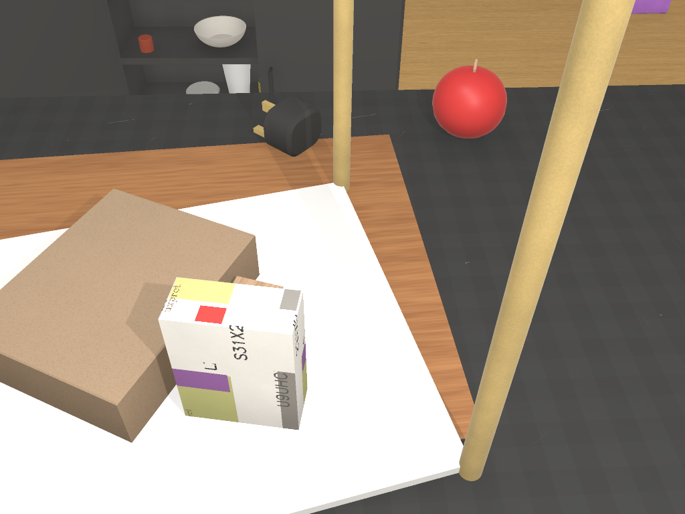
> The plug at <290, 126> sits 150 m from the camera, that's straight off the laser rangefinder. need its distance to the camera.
About 0.516 m, going by the photo. Is 150 m a typo?
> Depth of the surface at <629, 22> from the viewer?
2.801 m
